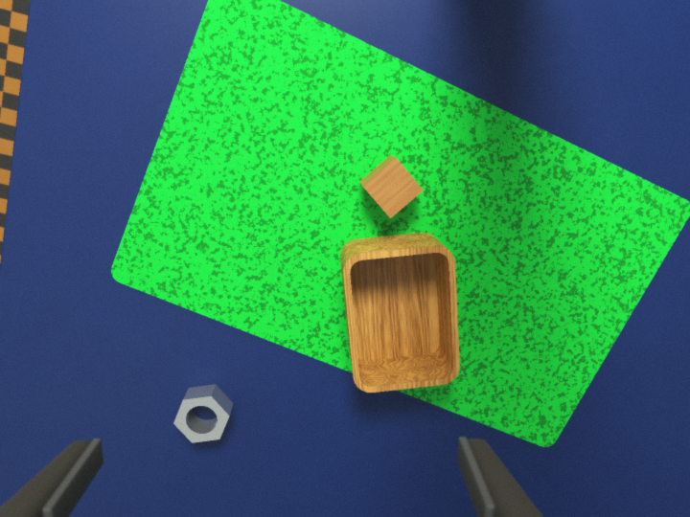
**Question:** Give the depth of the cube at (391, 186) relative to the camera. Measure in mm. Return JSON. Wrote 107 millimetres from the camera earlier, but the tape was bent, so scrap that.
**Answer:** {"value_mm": 374}

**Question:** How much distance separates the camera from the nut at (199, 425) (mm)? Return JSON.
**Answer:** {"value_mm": 435}

